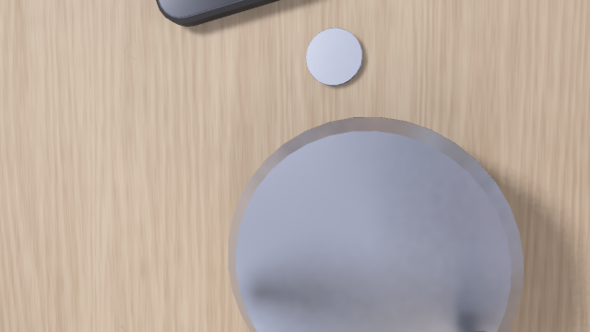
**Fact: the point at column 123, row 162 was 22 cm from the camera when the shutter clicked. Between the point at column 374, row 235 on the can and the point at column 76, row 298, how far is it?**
15.8 cm

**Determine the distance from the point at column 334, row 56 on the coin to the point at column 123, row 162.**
10.8 cm

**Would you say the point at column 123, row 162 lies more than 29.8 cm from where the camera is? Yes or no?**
no

